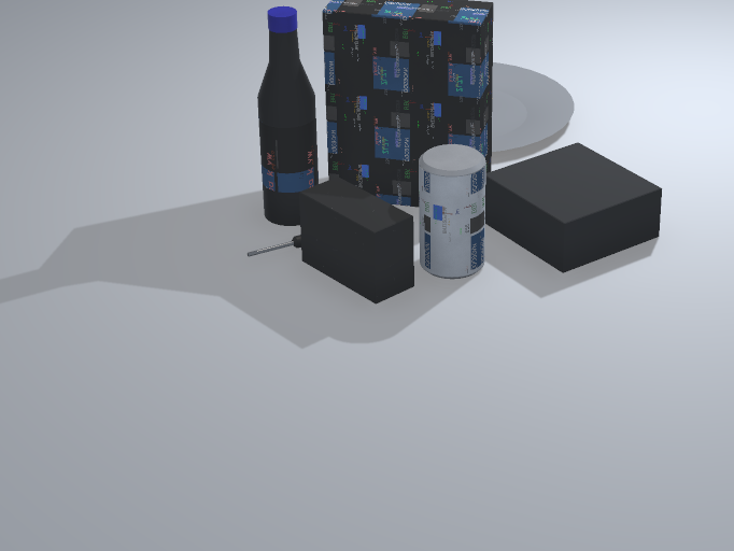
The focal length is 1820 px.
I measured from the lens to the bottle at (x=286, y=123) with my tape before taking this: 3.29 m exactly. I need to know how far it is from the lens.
3.29 m.
